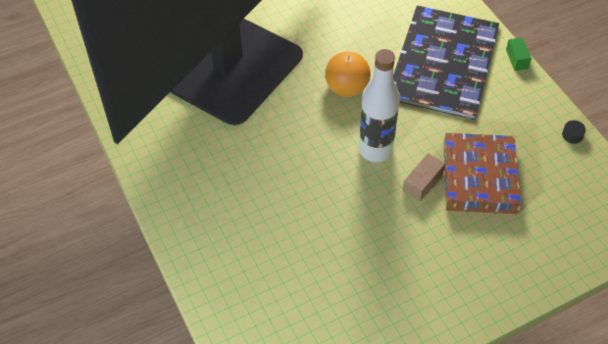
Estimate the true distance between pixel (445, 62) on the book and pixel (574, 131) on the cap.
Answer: 0.9 feet
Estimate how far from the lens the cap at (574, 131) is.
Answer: 4.9 feet
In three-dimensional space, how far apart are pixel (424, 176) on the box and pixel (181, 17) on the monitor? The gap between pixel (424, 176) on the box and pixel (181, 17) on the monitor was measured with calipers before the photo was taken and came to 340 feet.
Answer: Roughly 1.5 feet. The 340 feet figure must have the wrong number or unit.
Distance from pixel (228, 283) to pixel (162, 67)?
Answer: 1.2 feet
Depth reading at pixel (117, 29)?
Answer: 4.1 feet
